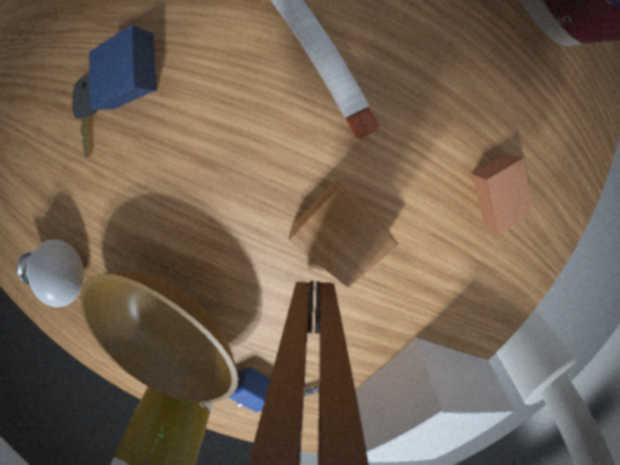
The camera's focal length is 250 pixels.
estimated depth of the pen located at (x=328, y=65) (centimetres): 7.4
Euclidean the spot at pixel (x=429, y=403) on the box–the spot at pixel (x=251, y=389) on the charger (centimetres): 10.7
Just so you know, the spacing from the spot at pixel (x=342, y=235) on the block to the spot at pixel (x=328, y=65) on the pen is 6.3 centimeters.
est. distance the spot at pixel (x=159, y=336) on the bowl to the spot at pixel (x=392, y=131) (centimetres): 18.3
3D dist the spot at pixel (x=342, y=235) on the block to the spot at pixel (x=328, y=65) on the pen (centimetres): 6.3
